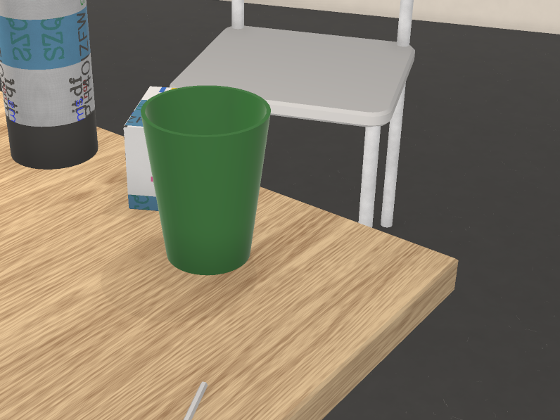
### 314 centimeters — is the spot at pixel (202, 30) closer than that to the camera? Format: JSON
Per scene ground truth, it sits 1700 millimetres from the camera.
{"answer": true}

